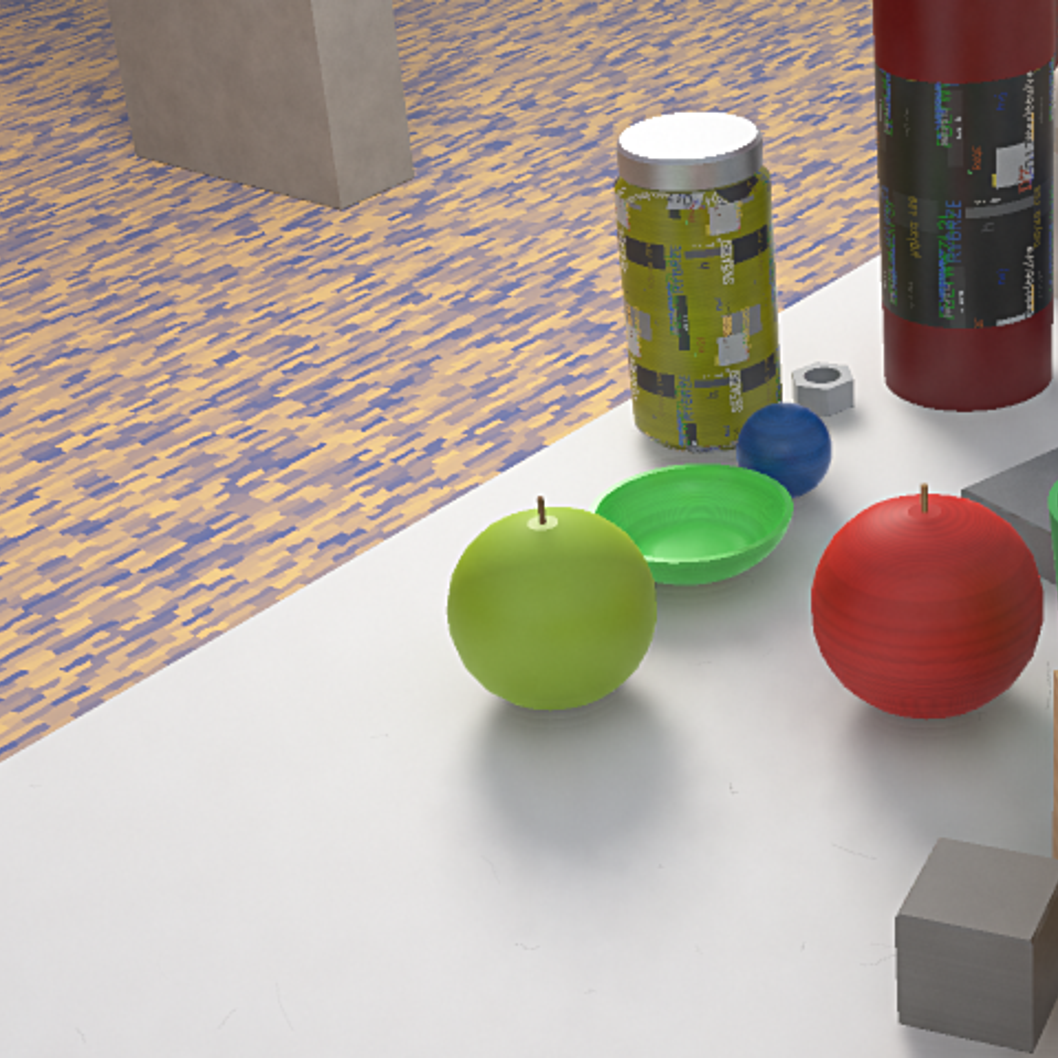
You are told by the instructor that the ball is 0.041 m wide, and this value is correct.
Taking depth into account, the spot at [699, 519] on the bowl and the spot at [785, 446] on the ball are 0.048 m apart.
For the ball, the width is 0.041 m.
